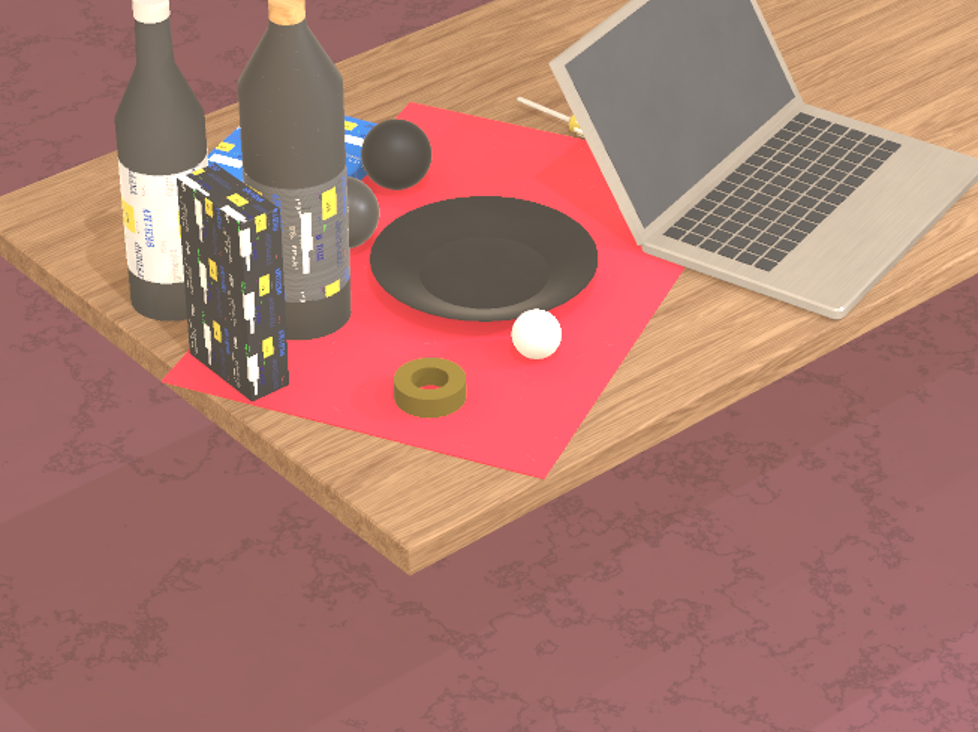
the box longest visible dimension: 0.19 m.
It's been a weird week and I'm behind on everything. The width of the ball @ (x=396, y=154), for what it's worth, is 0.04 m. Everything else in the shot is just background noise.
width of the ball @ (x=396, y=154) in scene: 0.04 m.
